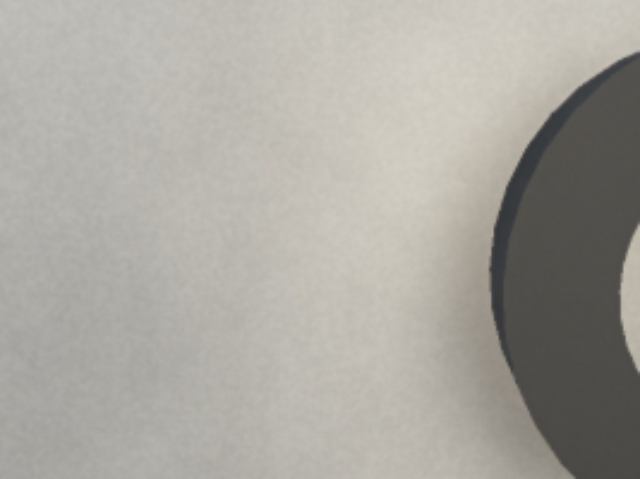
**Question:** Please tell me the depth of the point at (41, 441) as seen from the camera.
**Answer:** That's 0.144 m.

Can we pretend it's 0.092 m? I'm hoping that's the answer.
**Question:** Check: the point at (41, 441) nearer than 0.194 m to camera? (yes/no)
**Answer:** Yes

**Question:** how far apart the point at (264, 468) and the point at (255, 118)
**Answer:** roughly 0.041 m

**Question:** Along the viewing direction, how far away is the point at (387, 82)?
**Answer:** I'd say 0.137 m.

